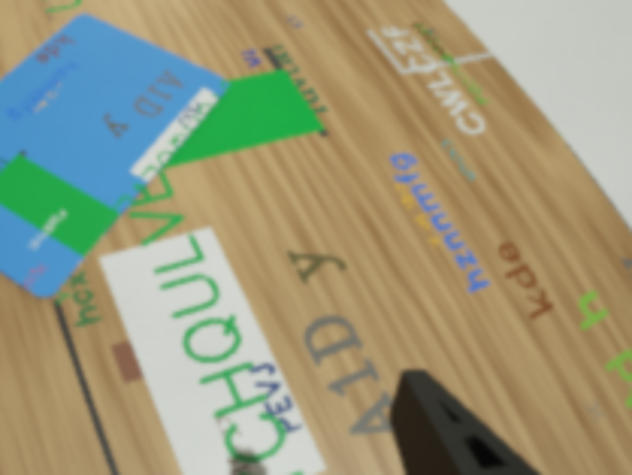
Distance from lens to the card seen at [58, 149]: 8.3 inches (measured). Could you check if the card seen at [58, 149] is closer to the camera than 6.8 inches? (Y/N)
N

